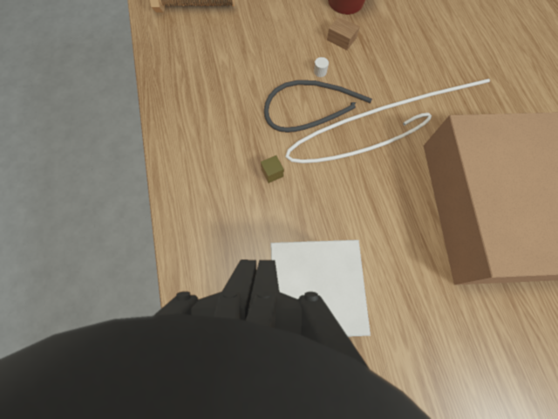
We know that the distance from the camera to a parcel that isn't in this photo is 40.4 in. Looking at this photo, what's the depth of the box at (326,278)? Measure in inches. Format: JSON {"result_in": 10.4}
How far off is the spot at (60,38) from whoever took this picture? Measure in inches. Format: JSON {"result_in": 64.2}
